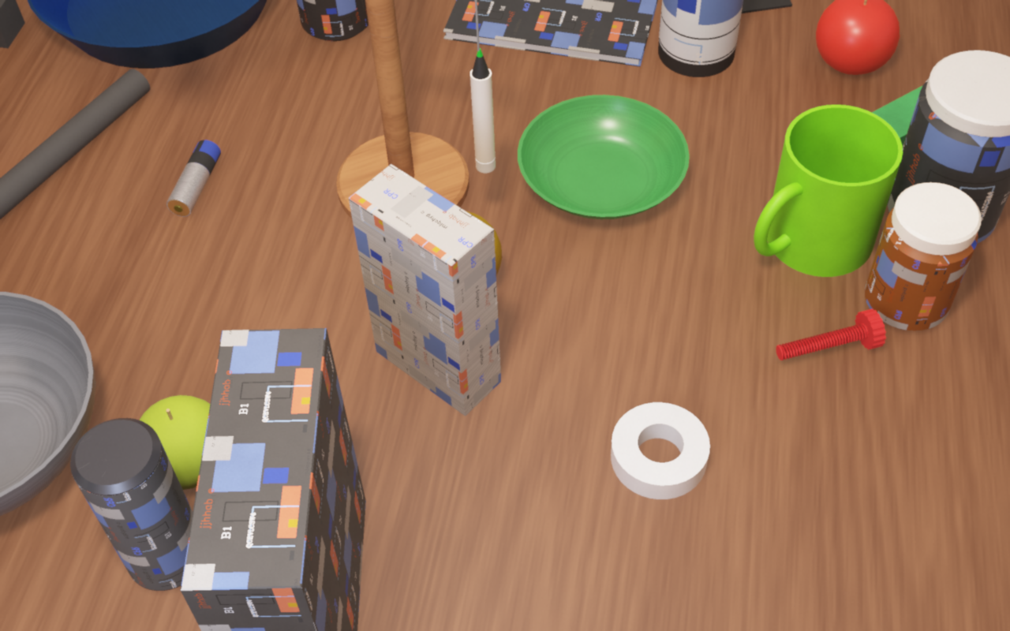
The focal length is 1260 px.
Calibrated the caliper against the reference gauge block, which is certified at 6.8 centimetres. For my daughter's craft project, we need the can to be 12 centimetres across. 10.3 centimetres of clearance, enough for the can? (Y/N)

Y.

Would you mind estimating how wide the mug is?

~8.2 centimetres.

